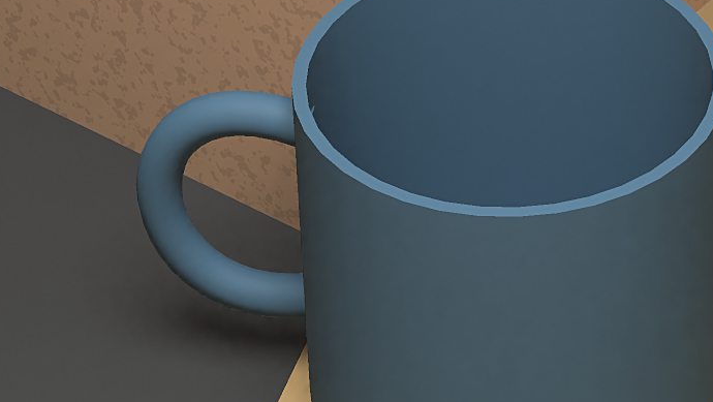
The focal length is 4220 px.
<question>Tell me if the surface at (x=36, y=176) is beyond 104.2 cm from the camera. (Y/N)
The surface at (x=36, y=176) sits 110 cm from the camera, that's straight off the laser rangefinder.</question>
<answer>Y</answer>
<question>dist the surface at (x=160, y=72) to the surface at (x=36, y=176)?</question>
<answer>4.6 cm</answer>
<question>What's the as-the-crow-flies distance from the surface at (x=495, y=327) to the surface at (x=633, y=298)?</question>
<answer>3.3 cm</answer>
